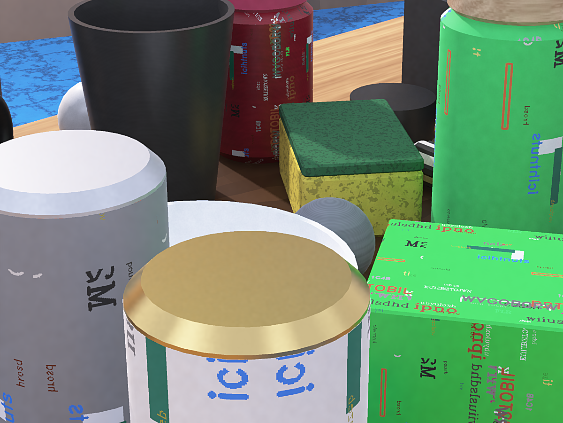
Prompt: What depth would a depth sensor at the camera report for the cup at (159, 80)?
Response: around 57.6 centimetres

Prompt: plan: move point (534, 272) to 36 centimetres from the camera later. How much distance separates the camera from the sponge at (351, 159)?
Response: around 58.1 centimetres

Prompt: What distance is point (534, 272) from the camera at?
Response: around 38.8 centimetres

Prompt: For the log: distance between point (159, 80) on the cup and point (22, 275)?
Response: around 27.5 centimetres

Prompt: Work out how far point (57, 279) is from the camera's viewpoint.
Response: around 31.1 centimetres

